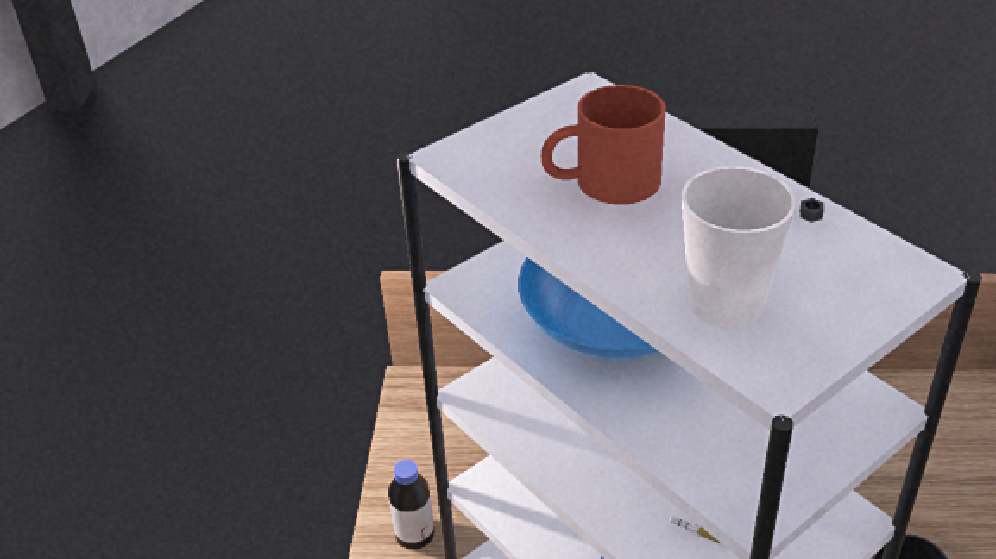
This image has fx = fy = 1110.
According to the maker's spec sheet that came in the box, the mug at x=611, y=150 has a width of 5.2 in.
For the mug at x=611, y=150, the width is 5.2 in.
